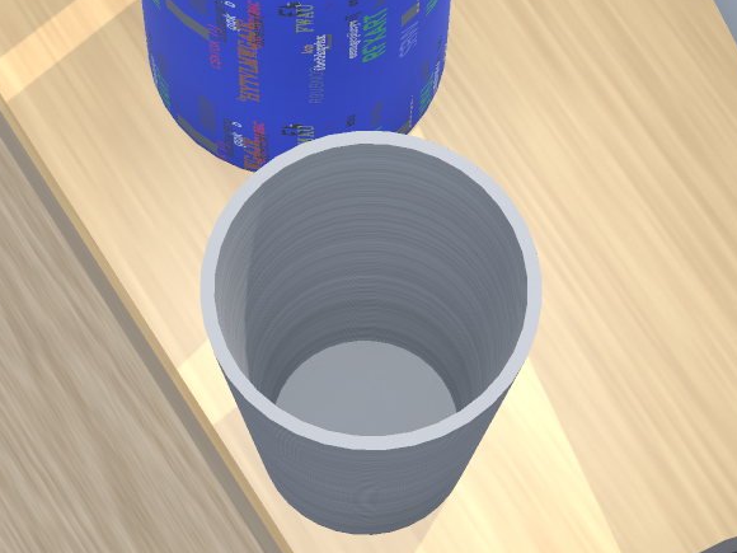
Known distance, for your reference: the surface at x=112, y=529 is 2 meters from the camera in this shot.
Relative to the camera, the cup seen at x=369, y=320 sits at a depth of 0.86 meters.
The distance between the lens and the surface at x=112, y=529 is 2 meters.
